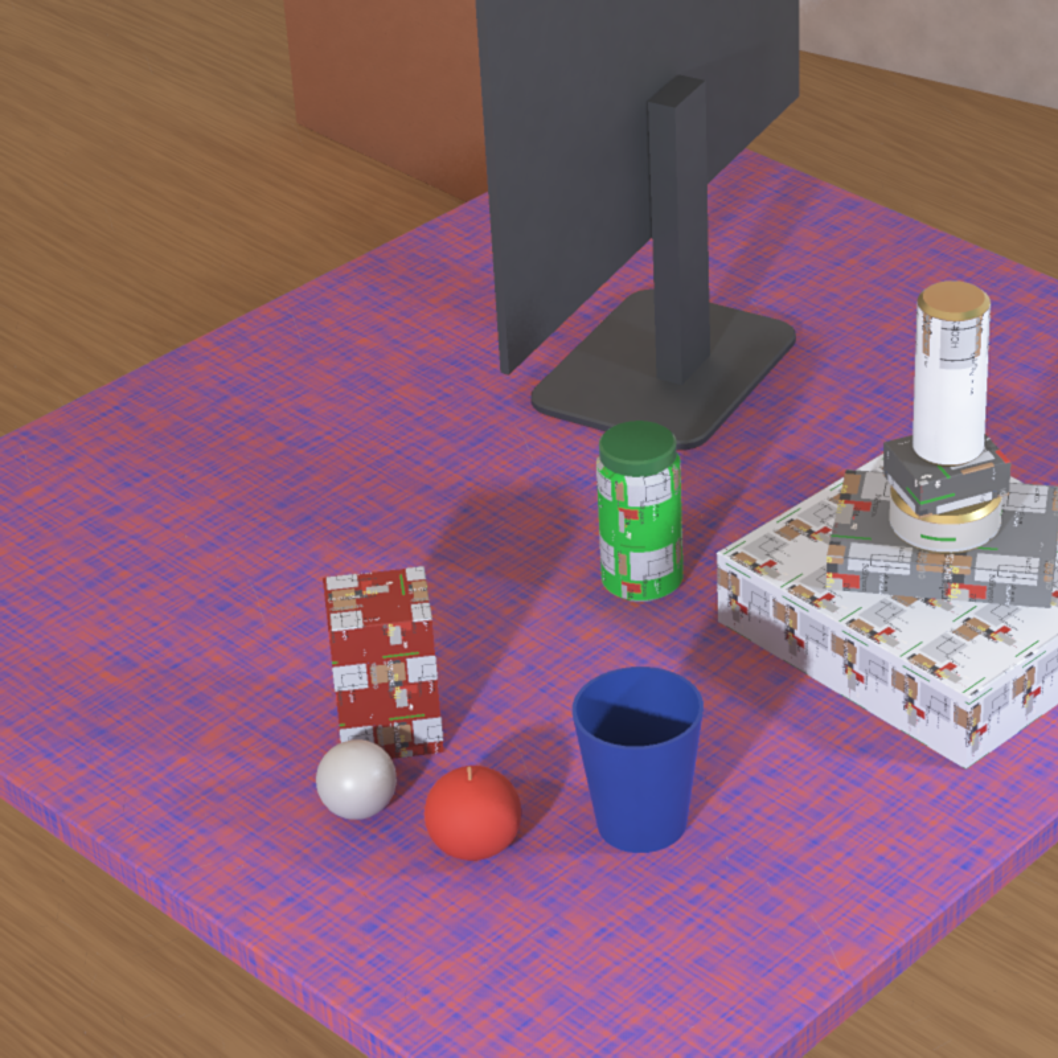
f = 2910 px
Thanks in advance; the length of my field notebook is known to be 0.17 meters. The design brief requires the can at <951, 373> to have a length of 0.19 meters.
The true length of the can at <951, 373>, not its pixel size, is 0.14 meters.
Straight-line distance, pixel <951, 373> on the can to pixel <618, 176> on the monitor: 0.41 meters.
